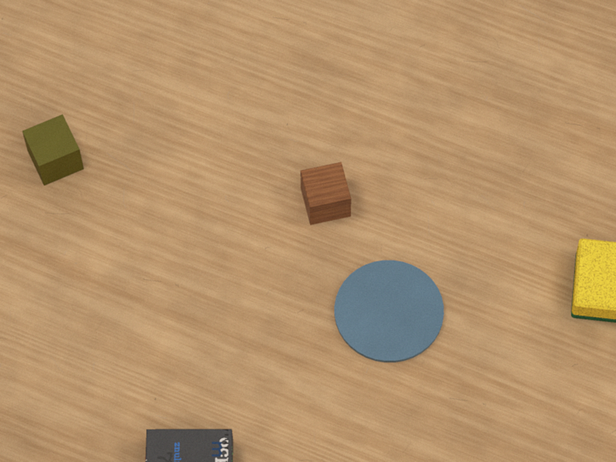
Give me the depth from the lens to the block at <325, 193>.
The block at <325, 193> sits about 1.79 m away.

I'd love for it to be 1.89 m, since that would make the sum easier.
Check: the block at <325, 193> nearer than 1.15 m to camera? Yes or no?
No.

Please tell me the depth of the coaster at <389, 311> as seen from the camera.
Depth: 1.78 m.

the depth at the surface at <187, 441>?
I'd say 1.7 m.

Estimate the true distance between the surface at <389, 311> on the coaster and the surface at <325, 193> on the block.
approx 0.11 m

